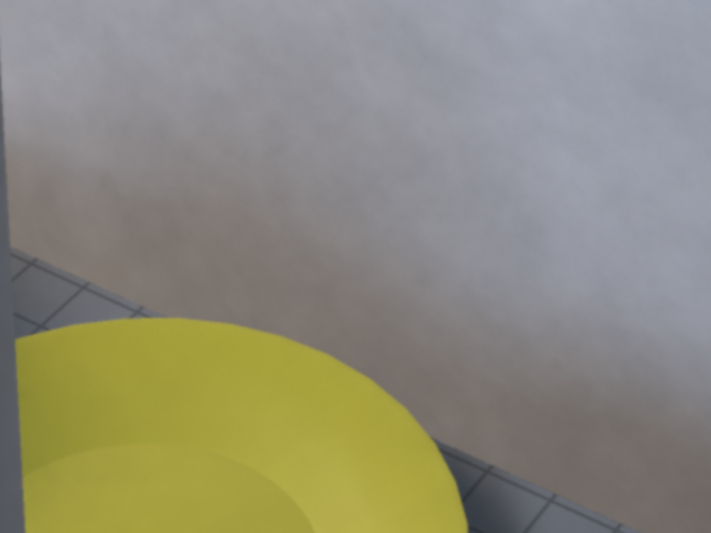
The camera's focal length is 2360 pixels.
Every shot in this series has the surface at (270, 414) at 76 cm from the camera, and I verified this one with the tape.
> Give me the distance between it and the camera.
76 cm
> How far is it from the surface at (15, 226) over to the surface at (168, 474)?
43.8 cm
